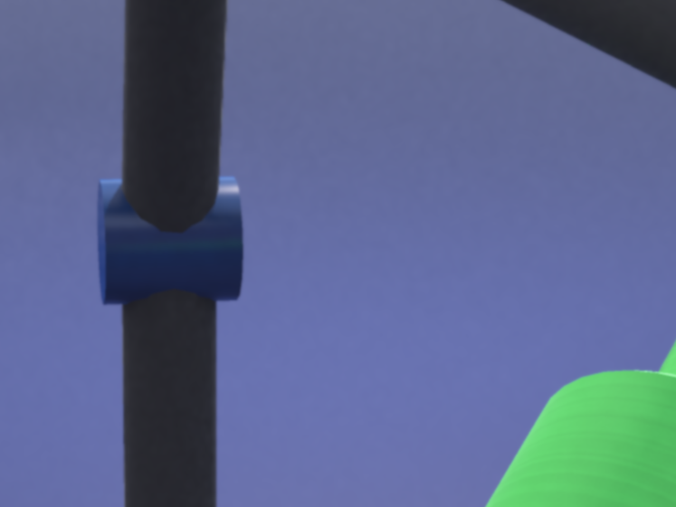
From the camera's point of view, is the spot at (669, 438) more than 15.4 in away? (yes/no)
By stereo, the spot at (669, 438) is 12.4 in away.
No
